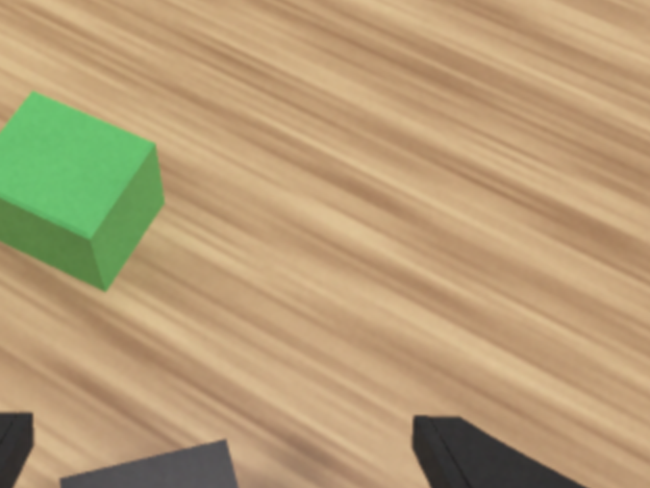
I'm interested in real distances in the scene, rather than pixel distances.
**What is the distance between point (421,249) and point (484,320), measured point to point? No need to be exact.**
~0.02 m.

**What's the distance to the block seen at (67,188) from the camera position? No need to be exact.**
~0.18 m.

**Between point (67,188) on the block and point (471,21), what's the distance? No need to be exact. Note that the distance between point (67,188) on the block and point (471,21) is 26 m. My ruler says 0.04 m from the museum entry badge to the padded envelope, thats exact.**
Roughly 0.12 m. The 26 m figure must have the wrong number or unit.

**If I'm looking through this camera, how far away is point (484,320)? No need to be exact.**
~0.2 m.

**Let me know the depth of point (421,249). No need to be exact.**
~0.21 m.

